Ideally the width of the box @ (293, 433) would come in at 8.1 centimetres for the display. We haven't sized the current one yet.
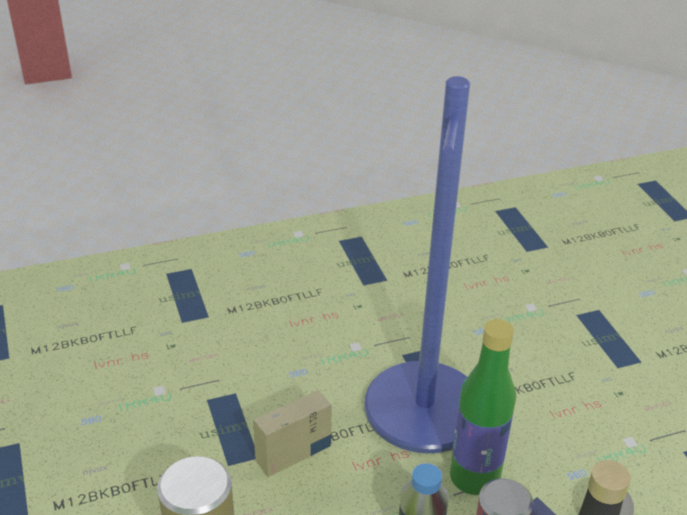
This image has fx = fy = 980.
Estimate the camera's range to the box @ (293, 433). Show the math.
True size ~ 9.5 cm
Edges: (255, 451), (330, 414)
Apparent size = sqrt((330 - 255)**2 + (451 - 414)**2) = 84 px
Distance from the camera = focal length * true size / apparent size = 980 * 9.5 / 84 = 110.8 cm
